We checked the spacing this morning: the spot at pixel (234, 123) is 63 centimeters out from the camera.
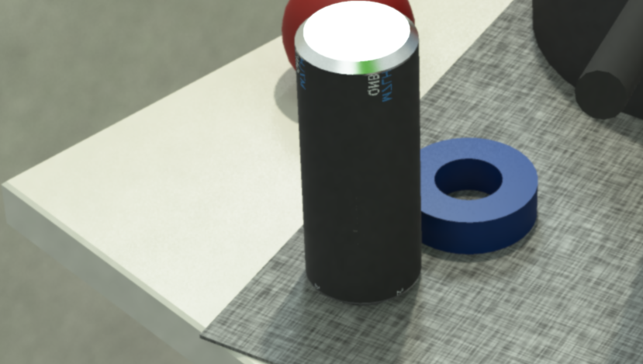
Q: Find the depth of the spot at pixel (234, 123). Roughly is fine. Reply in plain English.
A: It's 63 centimeters away.
